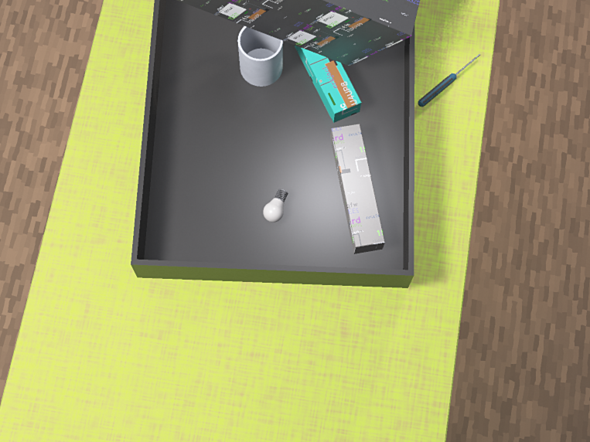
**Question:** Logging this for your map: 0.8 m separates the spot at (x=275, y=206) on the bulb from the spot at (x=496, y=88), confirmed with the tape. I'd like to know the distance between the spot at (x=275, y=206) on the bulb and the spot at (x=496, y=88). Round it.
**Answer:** 0.8 m

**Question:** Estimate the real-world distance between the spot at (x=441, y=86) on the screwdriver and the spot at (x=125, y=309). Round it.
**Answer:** approximately 0.5 m

